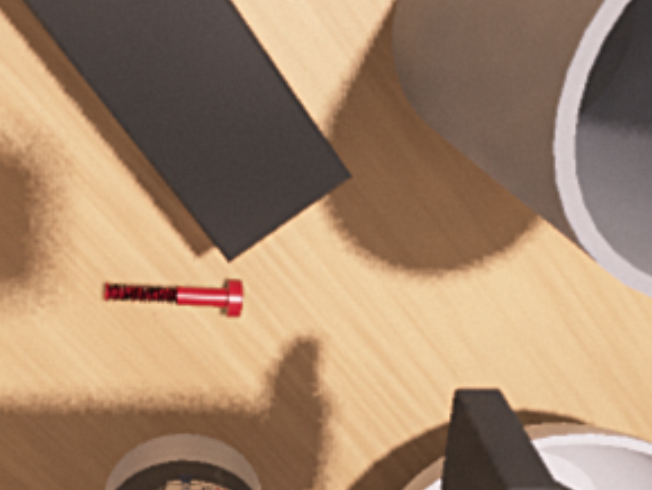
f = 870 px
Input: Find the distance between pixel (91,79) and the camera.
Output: ~19 centimeters.
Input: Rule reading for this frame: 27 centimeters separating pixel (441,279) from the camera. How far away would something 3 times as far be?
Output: 81 centimeters.
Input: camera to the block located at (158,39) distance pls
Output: ~20 centimeters.
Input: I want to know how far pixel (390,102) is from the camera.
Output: ~25 centimeters.
